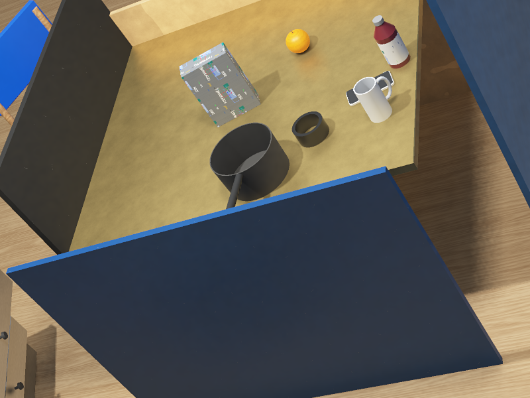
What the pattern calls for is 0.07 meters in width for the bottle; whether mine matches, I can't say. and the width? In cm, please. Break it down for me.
Depth ≈ 303.0 cm
Edge pixels: (379, 47), (400, 35)
Span in pixels = √((400 - 379)² + (47 - 35)²) = 24 px
Focal length ≈ 1070 px
Physical span = depth × span in pixels / focal length = 303.0 × 24 / 1070 = 6.8 cm
